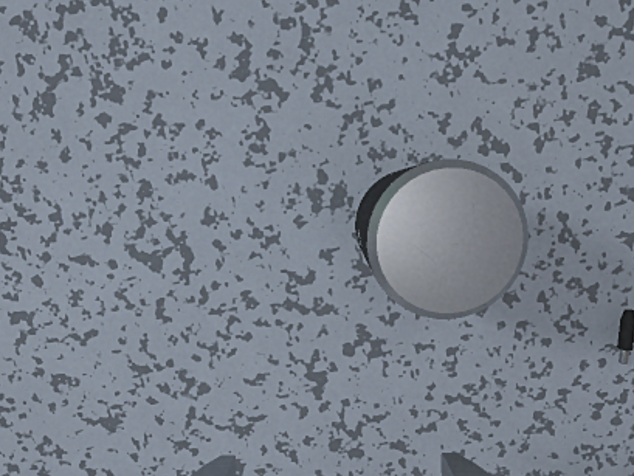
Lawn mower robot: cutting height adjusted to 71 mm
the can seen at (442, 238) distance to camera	212 mm
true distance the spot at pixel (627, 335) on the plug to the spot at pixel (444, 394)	130 mm
